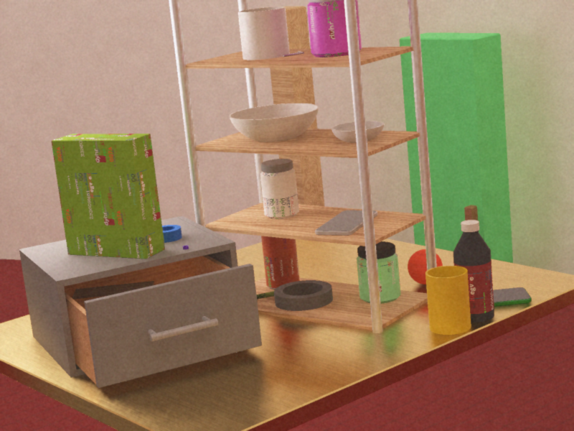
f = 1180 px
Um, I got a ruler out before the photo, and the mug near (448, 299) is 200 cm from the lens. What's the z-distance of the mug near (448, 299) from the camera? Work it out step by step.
Distance ≈ 200.0 cm, as given
Answer: 200.0 cm
